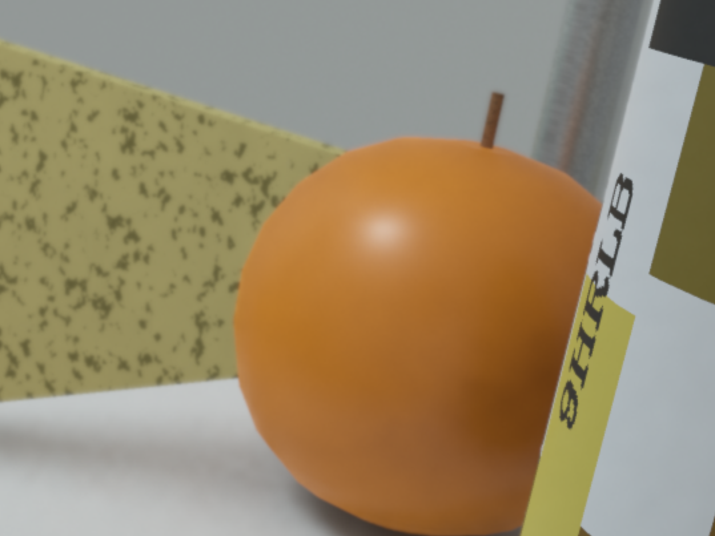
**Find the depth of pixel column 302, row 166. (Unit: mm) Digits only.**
686

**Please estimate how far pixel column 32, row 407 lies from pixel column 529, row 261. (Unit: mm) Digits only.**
116

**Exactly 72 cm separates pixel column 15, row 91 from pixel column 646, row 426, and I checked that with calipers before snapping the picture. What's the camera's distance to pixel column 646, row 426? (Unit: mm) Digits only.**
137

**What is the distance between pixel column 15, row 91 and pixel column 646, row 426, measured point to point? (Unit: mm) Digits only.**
720

